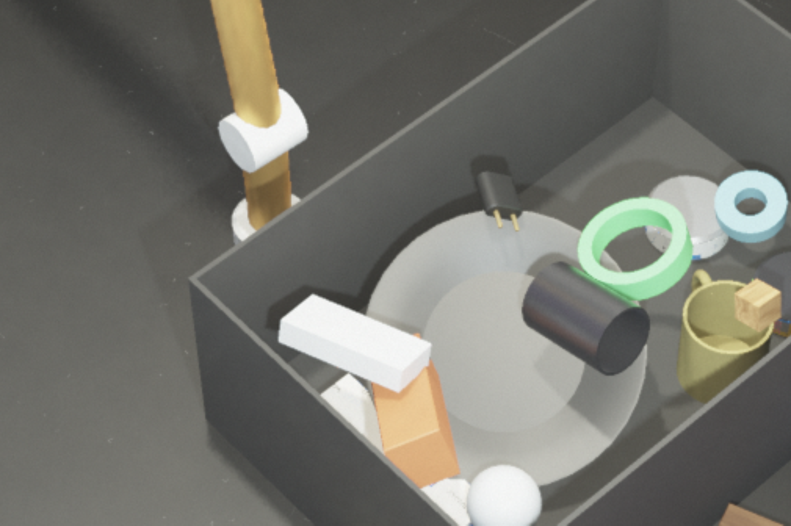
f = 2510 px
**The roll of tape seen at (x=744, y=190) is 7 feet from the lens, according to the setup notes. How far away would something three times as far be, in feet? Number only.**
21

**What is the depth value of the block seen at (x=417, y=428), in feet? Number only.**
6

